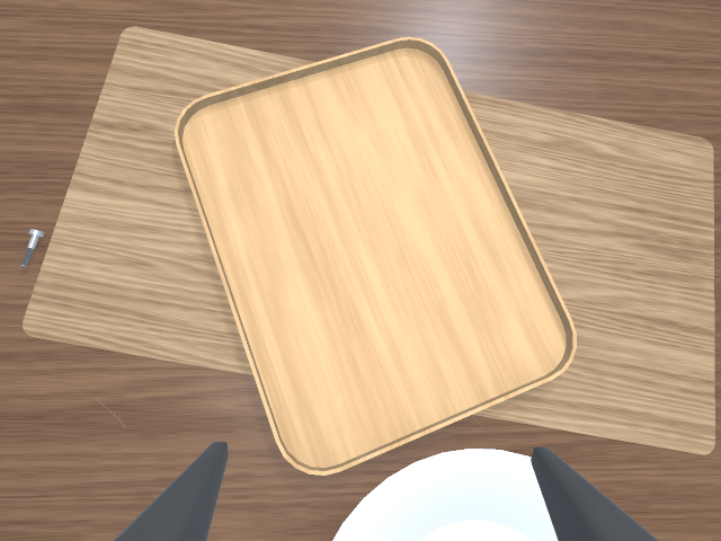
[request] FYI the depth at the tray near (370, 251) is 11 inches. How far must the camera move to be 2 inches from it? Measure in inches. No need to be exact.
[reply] Going by the figure you gave, it's 9 inches.
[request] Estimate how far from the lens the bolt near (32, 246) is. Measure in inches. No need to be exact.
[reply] That's 10 inches.
